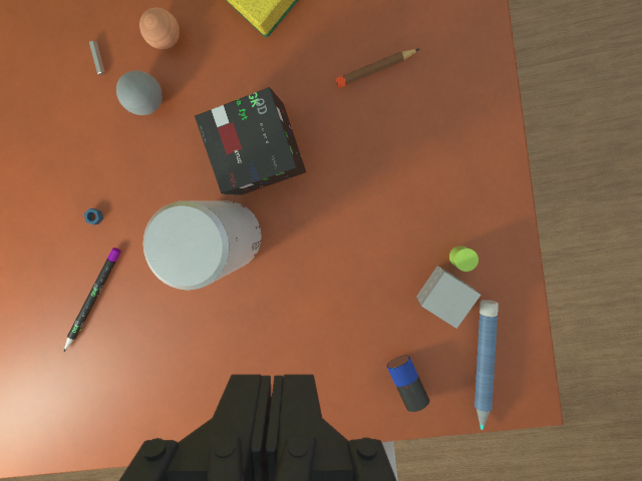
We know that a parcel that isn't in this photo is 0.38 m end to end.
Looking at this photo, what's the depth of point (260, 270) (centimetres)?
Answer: 43.3 centimeters.
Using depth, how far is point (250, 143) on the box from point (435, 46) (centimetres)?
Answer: 20.7 centimeters.
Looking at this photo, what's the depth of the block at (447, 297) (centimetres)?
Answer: 37.5 centimeters.
